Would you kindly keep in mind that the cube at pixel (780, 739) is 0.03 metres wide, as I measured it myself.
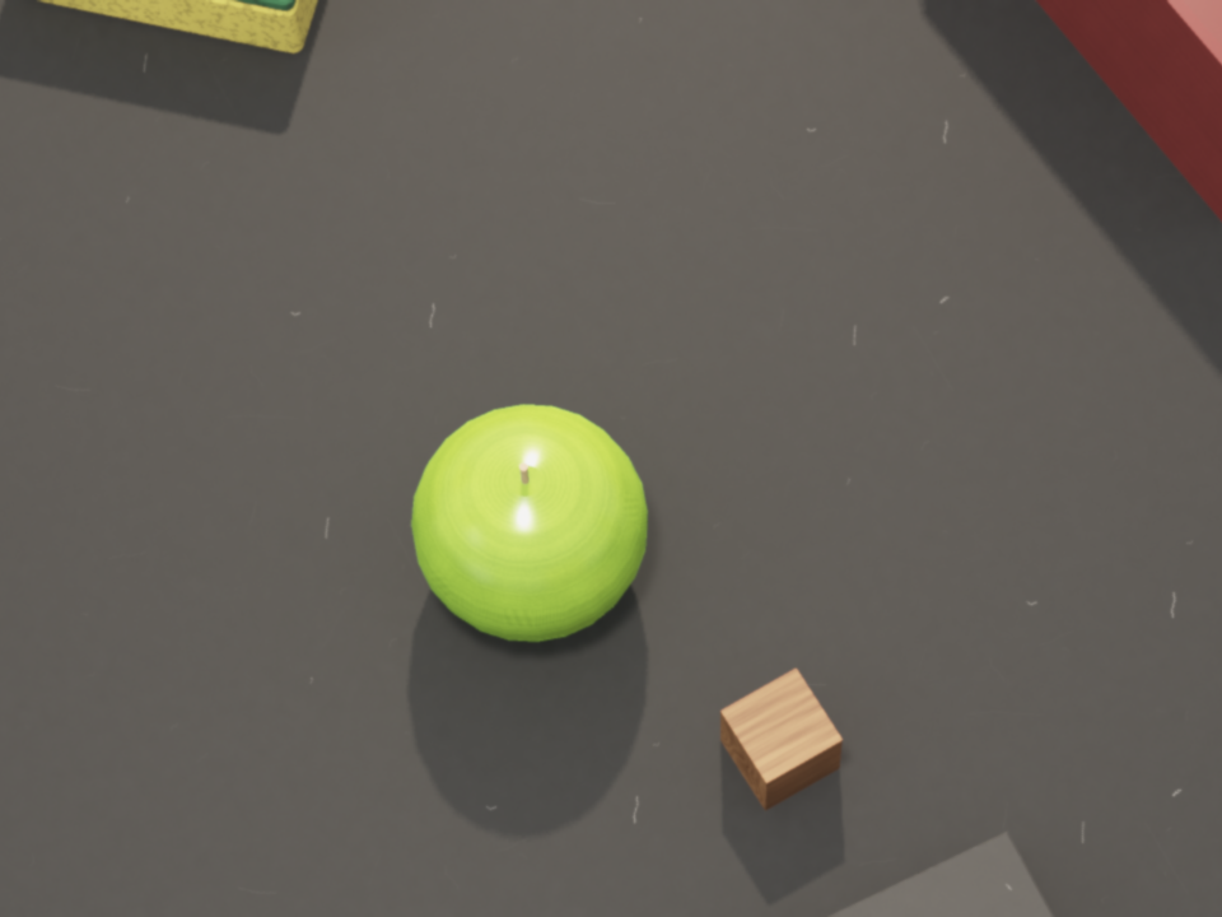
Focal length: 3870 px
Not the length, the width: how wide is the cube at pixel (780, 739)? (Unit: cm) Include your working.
True size ~ 3.0 cm (from the question)
No estimate is needed, so the answer is 3.0 cm.
